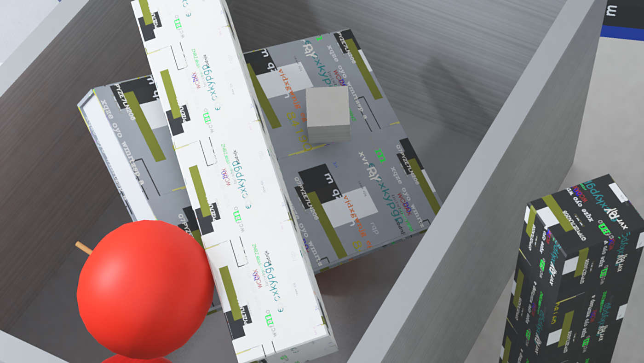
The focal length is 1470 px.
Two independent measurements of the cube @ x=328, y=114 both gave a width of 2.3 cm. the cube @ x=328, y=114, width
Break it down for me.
Actual span = 2.3 cm (from the question)
There's nothing to calculate: the width is 2.3 cm.
